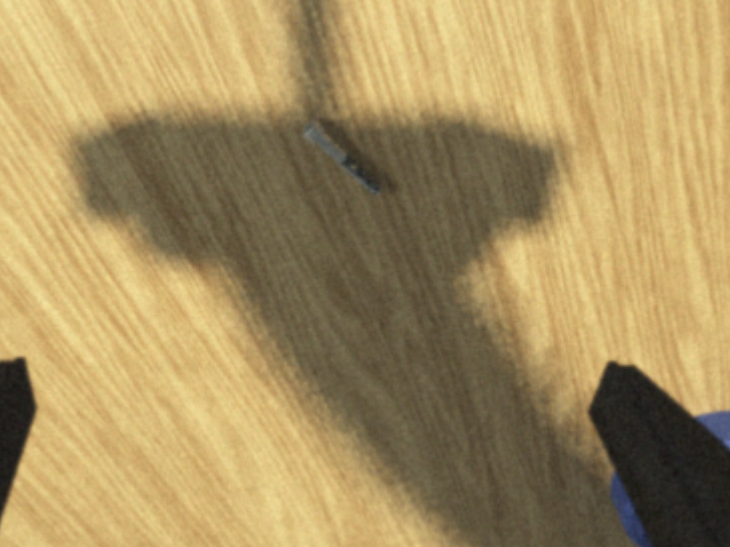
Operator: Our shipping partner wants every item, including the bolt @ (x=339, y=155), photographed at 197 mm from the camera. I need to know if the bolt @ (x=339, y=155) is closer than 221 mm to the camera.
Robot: No
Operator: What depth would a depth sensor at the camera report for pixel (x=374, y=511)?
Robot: About 393 mm
